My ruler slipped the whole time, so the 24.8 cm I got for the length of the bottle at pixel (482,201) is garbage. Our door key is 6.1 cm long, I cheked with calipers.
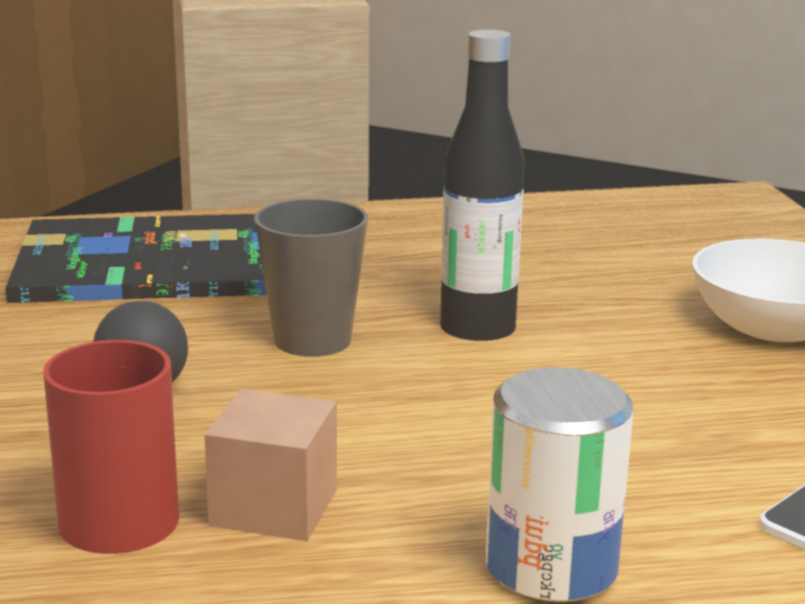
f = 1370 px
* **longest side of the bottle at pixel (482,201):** 23.5 cm
